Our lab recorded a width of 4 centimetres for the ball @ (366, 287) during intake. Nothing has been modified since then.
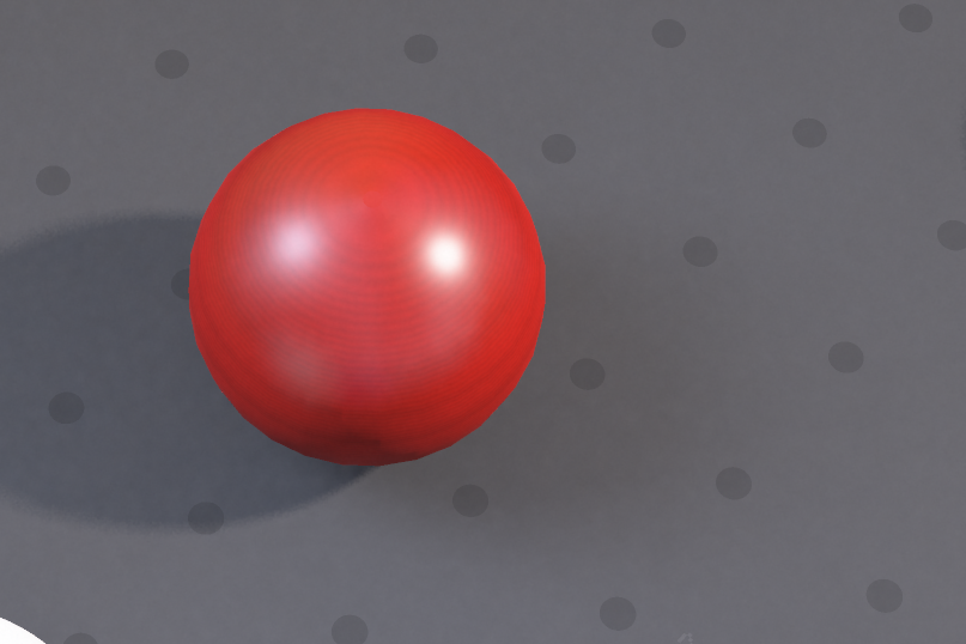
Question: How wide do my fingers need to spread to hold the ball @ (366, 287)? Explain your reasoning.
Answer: Physical span = 4.0 cm (as stated)
There's nothing to calculate: the width is 4.0 cm.
